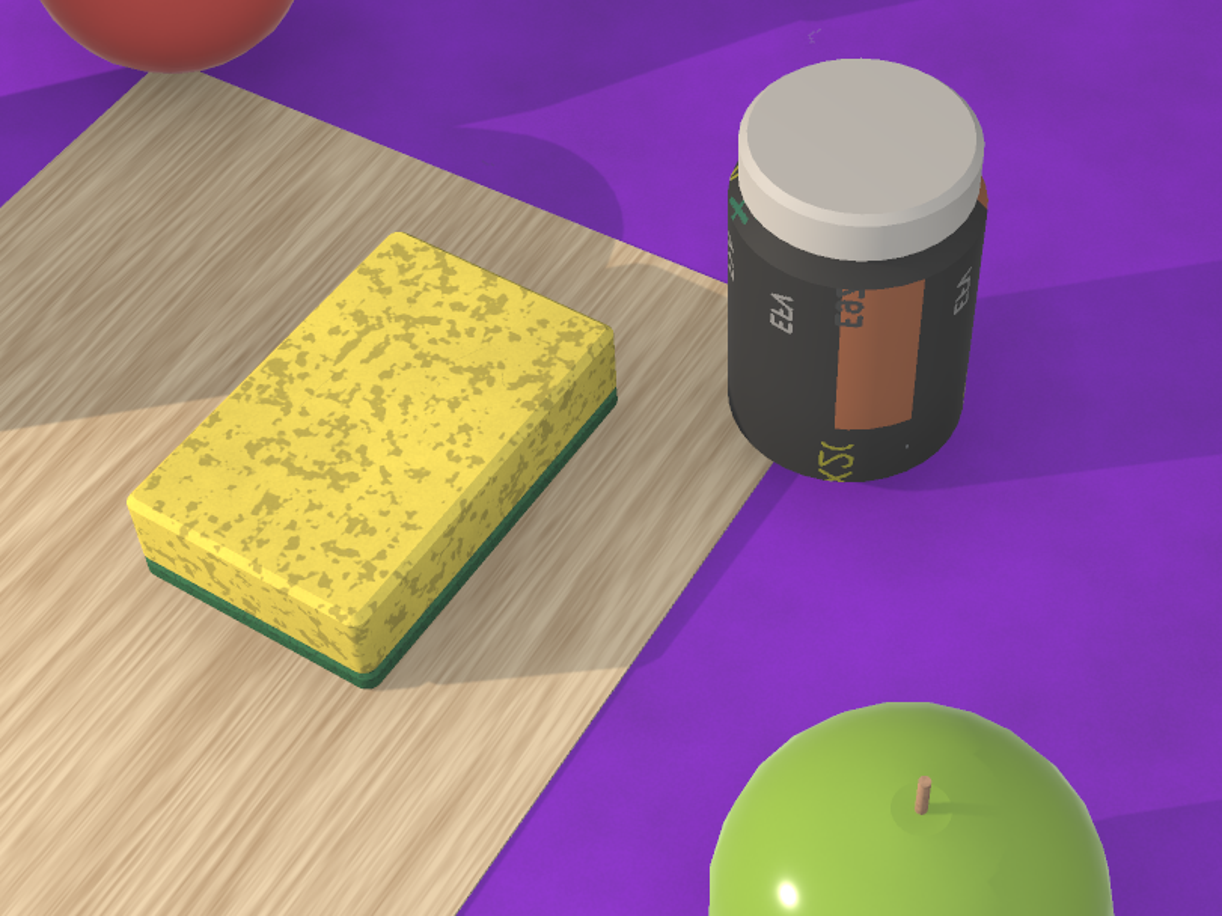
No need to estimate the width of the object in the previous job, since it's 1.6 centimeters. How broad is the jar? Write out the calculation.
Distance from the camera ≈ 52.6 cm
Opposite edges: (728, 270), (980, 270)
Size in the image = 980 − 728 = 252 px
Focal length ≈ 2190 px
Actual size = distance from the camera × size in the image ÷ focal length = 52.6 × 252 ÷ 2190 = 6.1 cm
